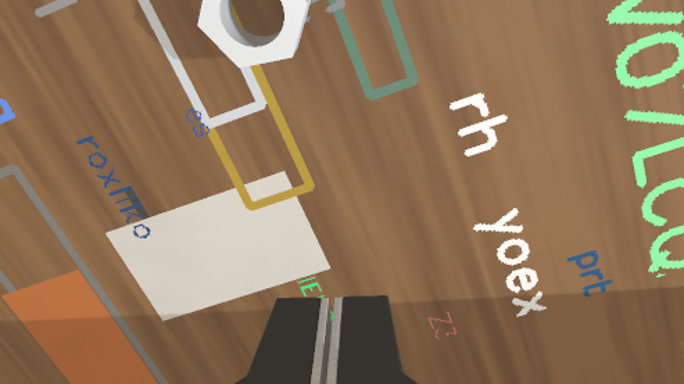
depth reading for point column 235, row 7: 17.3 centimetres
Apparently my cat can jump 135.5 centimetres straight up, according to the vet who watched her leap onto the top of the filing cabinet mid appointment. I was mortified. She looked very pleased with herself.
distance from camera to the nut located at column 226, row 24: 16.6 centimetres
